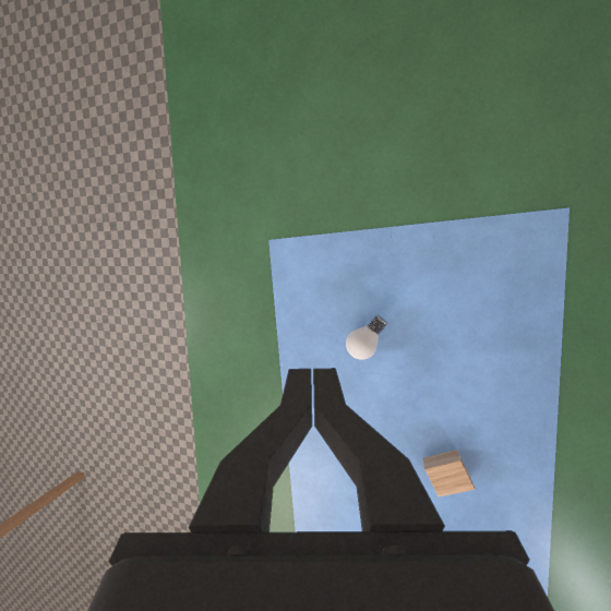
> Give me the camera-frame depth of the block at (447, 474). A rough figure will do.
13 inches
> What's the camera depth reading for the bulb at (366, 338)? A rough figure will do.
12 inches
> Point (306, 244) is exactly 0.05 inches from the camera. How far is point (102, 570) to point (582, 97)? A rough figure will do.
110 inches
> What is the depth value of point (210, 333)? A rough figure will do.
16 inches
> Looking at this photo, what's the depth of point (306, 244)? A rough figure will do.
0.05 inches can't be right. It looks like about 14 inches.
